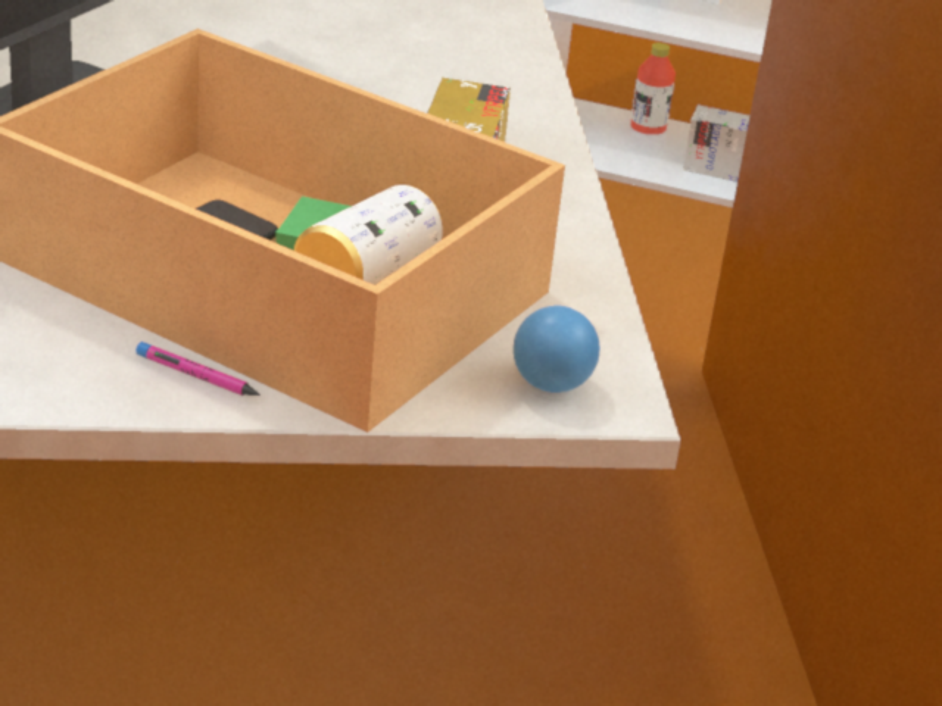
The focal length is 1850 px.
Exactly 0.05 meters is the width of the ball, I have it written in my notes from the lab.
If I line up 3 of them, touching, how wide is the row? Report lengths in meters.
0.15 m

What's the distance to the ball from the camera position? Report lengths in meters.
1.05 m

